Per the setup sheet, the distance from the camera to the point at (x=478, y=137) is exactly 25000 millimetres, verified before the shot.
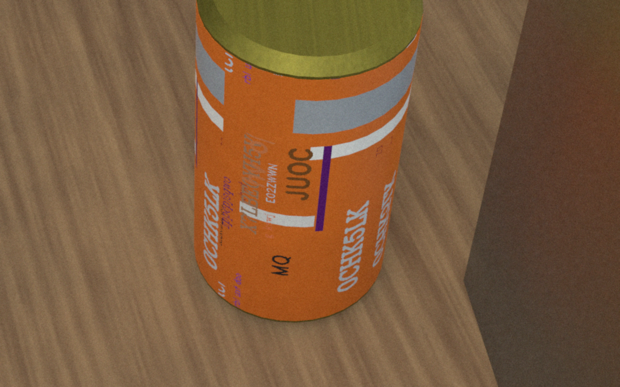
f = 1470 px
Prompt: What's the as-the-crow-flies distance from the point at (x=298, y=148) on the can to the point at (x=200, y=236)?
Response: About 75 millimetres.

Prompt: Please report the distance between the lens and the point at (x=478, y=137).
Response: About 559 millimetres, going by the photo. Is 25000 millimetres a typo?

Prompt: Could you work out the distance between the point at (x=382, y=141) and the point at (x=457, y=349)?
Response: About 91 millimetres.

